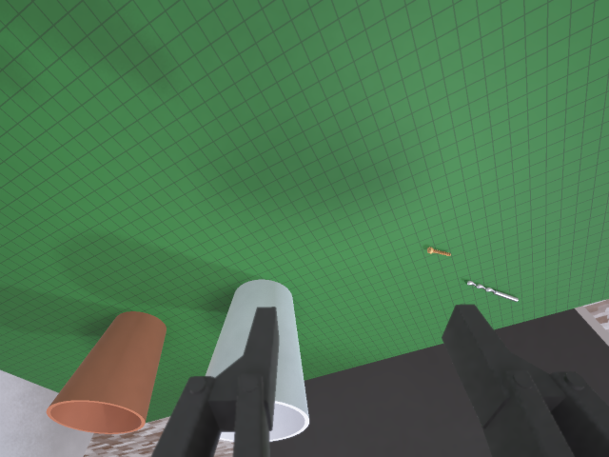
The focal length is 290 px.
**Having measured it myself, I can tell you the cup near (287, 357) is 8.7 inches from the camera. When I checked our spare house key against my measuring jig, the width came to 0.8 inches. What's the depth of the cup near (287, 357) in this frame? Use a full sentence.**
The camera sees the cup near (287, 357) at a depth of 8.7 inches.

